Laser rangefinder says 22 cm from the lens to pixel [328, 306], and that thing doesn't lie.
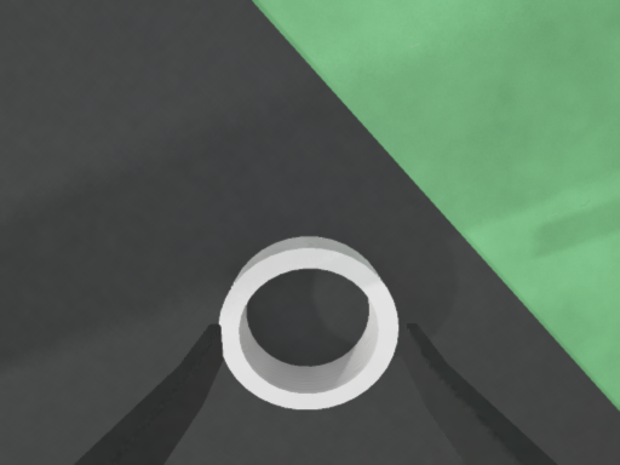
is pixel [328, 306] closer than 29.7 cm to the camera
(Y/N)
Y

